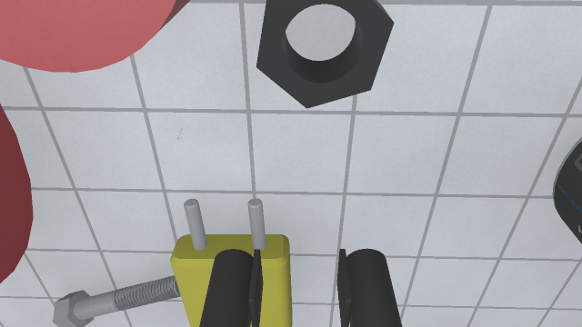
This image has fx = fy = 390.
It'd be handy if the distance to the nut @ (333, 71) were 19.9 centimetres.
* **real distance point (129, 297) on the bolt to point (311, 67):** 10.6 centimetres
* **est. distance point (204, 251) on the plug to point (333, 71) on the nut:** 7.1 centimetres
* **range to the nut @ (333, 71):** 8.8 centimetres
